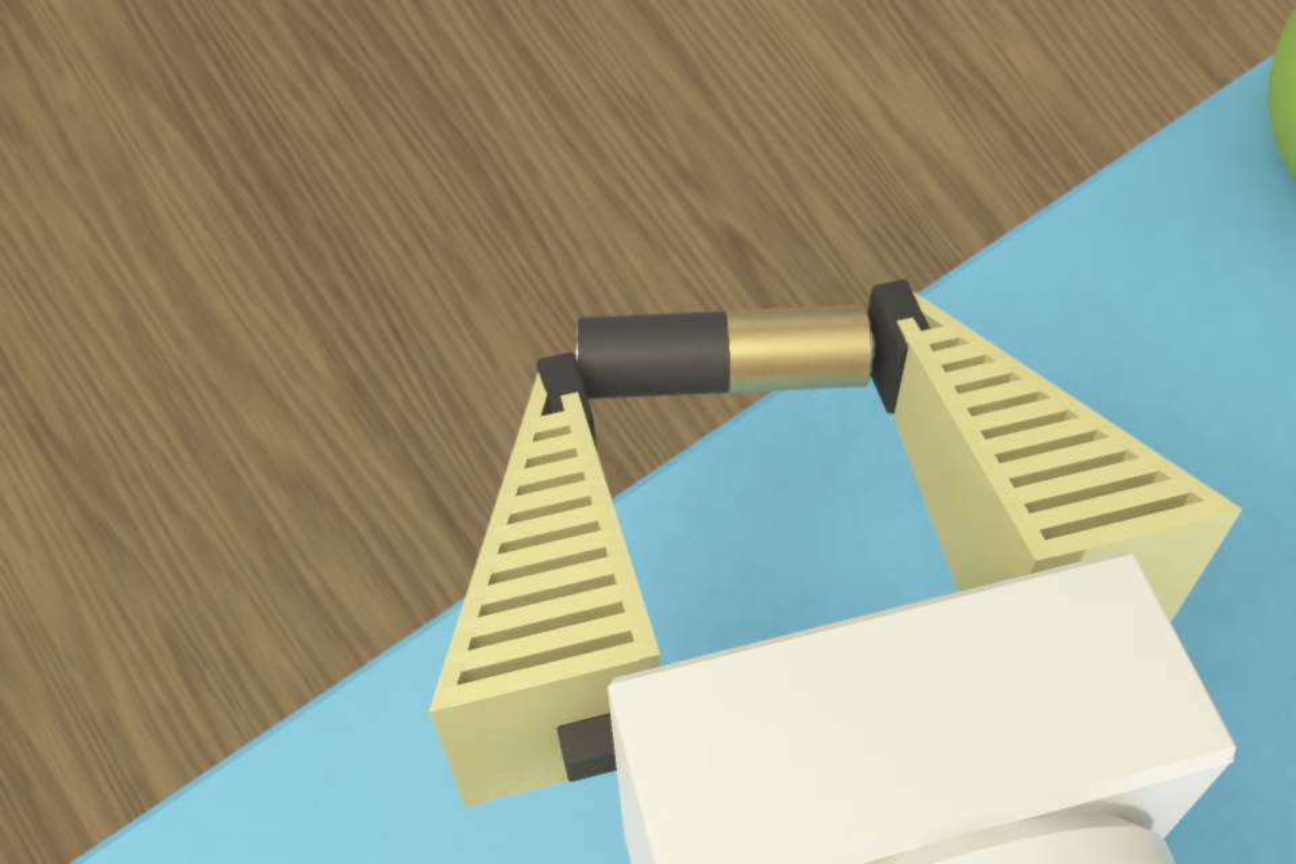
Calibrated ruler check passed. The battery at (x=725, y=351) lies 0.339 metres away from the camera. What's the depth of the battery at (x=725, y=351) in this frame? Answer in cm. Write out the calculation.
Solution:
Distance = 33.9 cm, as given
There's nothing to calculate: the depth is 33.9 cm.
